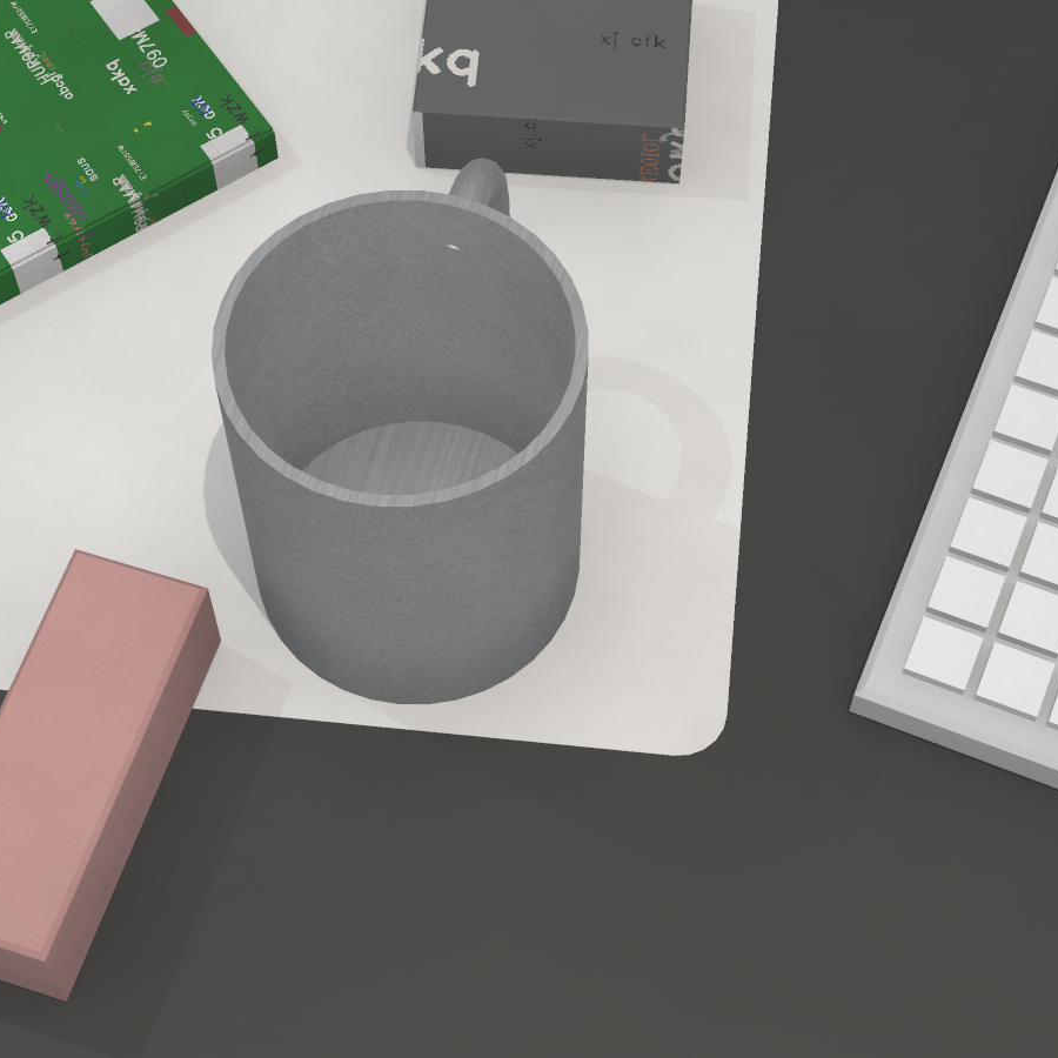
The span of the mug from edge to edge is 84 millimeters.
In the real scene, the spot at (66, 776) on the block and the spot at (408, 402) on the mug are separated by 142 millimeters, point to point.
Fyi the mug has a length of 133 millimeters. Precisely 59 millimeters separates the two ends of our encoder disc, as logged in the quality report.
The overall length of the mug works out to 133 millimeters.
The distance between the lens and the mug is 648 millimeters.
